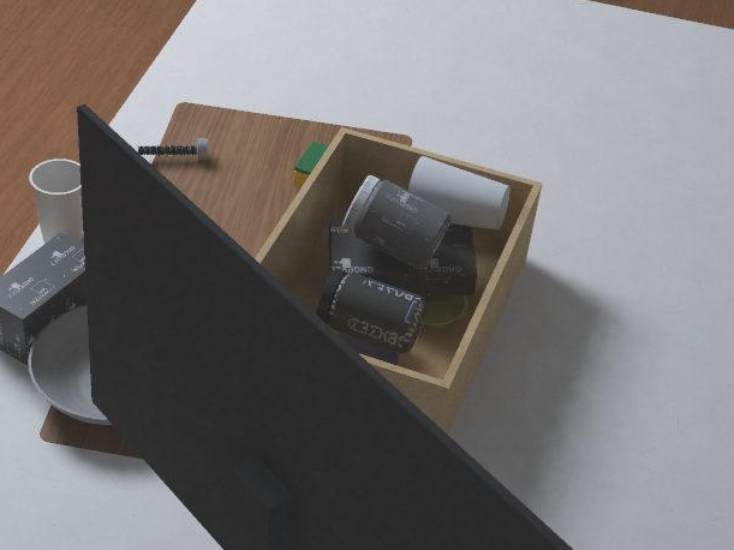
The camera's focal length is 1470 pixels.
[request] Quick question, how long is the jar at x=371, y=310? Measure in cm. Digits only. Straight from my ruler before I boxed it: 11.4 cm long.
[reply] 11.4
